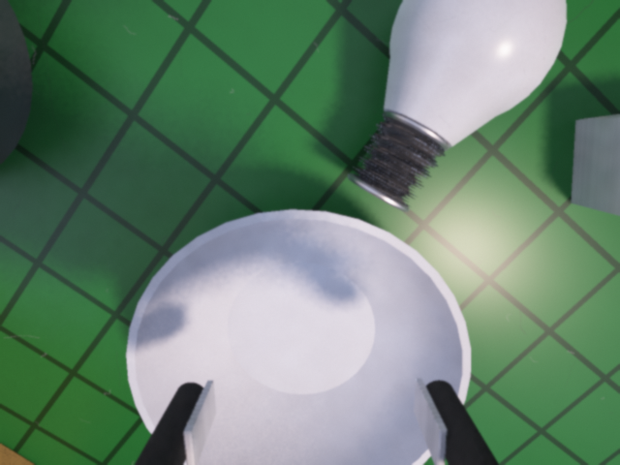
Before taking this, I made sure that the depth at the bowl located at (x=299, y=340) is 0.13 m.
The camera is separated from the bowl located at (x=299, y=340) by 0.13 m.
